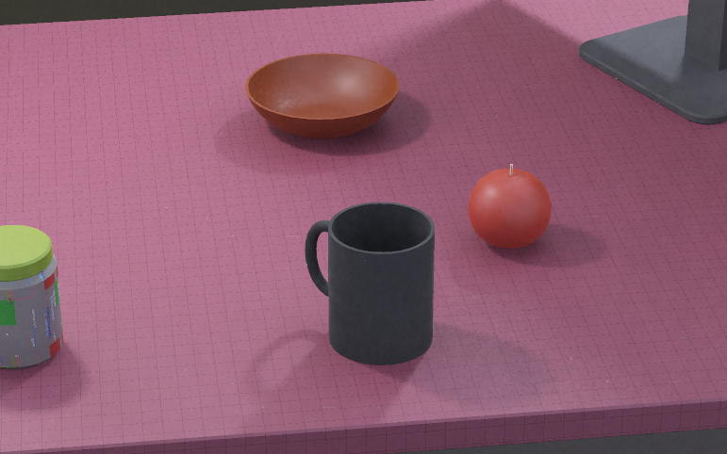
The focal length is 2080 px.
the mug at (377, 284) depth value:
1.7 m.
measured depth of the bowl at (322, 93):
2.1 m.
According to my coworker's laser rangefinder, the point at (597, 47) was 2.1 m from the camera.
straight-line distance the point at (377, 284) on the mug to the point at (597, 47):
0.6 m.
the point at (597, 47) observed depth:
2.1 m.
